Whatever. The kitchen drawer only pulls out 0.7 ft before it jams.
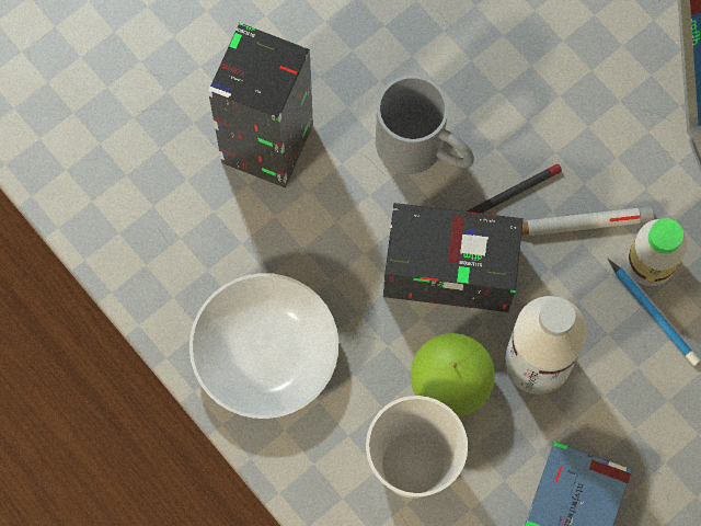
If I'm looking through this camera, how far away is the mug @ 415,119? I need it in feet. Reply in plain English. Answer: Around 6.1 ft.
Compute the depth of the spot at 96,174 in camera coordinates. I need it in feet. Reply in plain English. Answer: Roughly 6 ft from the viewpoint.
